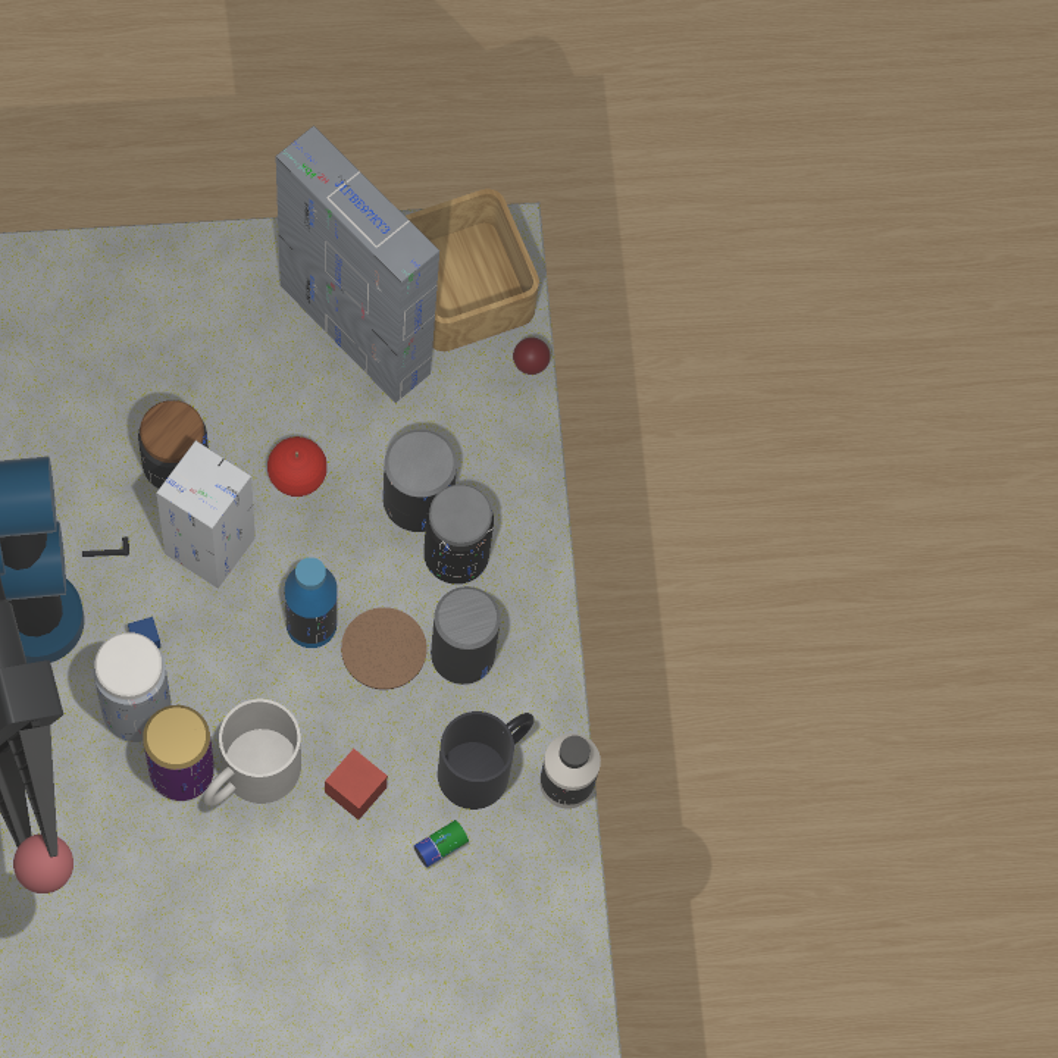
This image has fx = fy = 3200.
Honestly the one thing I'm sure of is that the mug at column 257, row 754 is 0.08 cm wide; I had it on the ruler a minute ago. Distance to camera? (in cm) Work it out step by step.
0.08 cm can't be right, so I'll go by the picture.
Actual size ≈ 8.1 cm
Edge pixels: (221, 753), (300, 753)
Size in the image = 300 − 221 = 79 px
Distance = focal length × actual size / size in the image = 3200 × 8.1 / 79 = 328.1 cm
